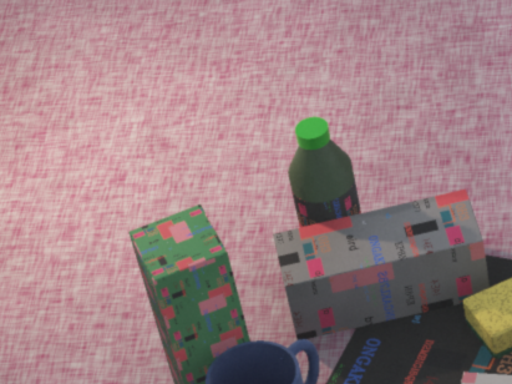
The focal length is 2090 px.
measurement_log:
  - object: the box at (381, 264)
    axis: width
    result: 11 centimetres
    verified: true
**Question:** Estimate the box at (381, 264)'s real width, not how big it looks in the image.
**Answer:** 11 centimetres

